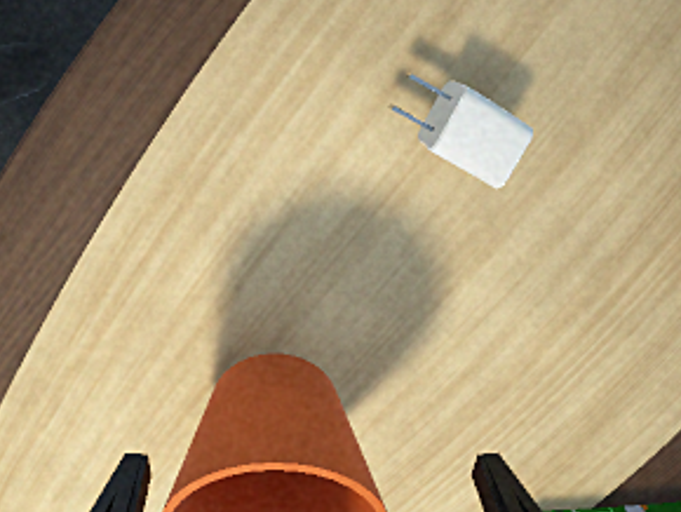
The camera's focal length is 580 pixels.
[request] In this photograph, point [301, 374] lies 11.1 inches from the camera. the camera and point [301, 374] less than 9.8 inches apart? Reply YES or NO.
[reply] NO
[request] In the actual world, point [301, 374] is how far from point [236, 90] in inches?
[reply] The vector from point [301, 374] to point [236, 90] has a length of 5.5 inches.
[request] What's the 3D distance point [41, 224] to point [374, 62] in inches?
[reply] The direct distance between point [41, 224] and point [374, 62] works out to 7 inches.
